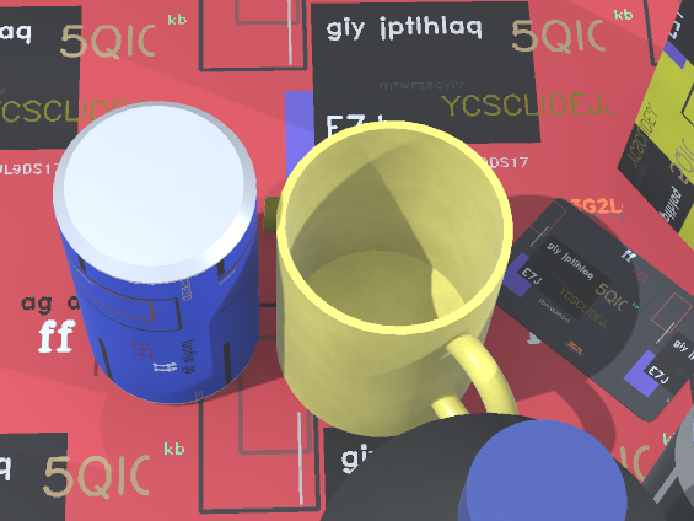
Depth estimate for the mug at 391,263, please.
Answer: 67.6 cm
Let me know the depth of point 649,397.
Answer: 66.1 cm
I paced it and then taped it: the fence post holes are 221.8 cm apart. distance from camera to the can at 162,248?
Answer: 54.6 cm
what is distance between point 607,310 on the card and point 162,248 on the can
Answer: 20.7 cm
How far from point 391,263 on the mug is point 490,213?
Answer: 9.1 cm
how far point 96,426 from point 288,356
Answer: 7.9 cm
